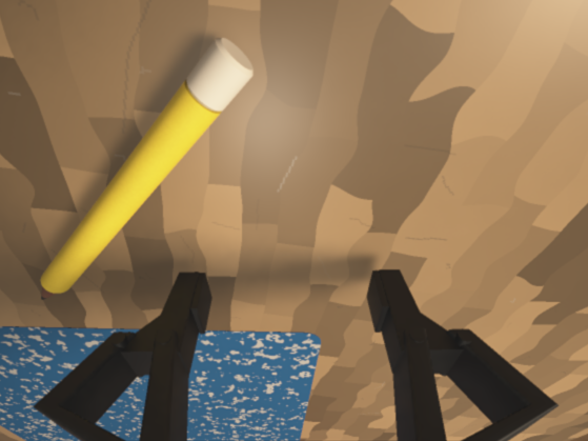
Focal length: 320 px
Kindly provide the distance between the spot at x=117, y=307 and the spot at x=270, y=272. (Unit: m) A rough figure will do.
0.08 metres
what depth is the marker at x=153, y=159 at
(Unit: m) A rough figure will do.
0.09 metres
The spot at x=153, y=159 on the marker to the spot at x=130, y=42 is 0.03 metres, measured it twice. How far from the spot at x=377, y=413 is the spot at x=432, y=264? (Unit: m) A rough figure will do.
0.18 metres
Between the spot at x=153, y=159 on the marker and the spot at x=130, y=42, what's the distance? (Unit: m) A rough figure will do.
0.03 metres
